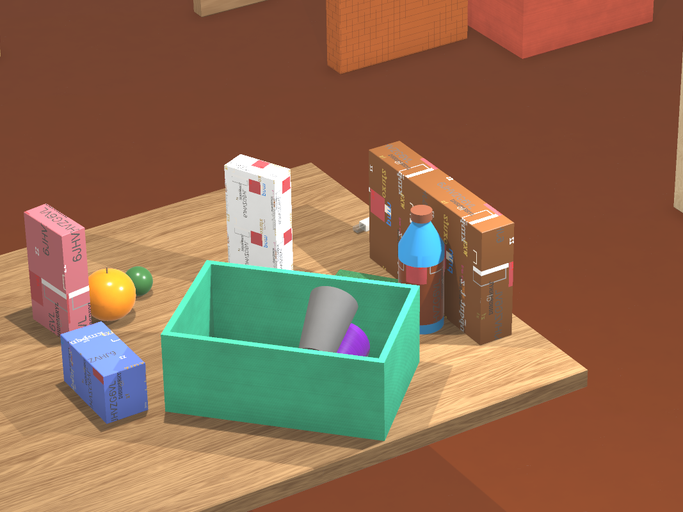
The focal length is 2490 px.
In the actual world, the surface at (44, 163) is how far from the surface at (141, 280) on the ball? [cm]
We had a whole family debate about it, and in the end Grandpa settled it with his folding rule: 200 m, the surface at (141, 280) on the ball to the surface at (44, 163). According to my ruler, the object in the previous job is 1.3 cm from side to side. That 200 m doesn't fit this picture. I'd estimate 198 cm.
